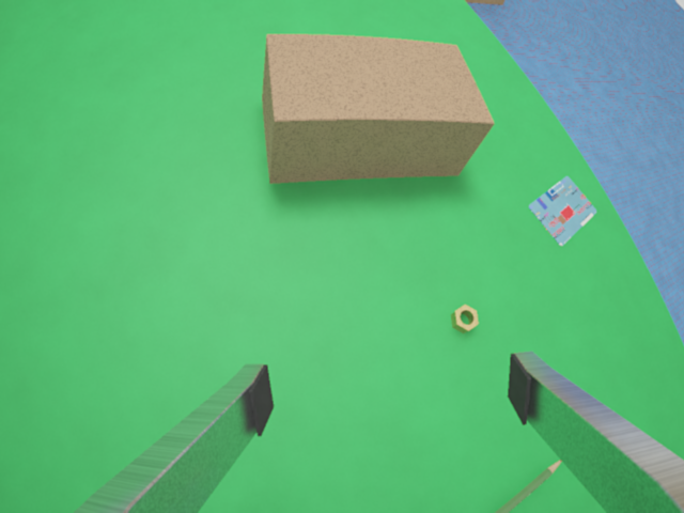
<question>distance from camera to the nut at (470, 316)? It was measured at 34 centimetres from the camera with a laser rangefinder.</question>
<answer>34 centimetres</answer>
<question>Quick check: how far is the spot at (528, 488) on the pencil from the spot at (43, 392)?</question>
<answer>~37.6 centimetres</answer>
